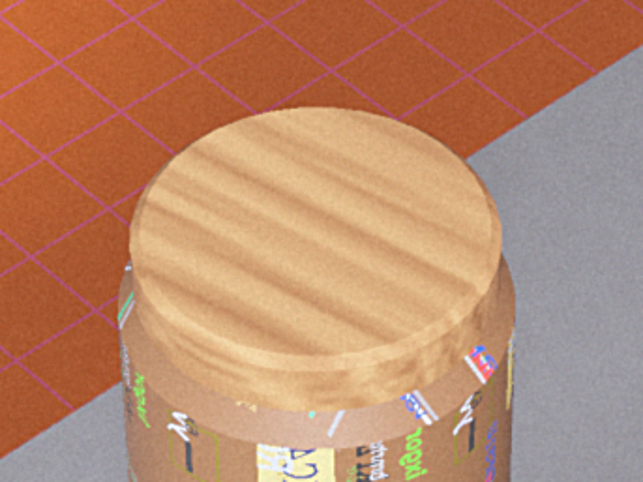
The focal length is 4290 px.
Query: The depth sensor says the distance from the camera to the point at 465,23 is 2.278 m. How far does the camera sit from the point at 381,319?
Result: Depth: 0.927 m.
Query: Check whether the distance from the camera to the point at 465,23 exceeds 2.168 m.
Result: yes
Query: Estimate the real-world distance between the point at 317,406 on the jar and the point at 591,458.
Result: It comes to 0.148 m.
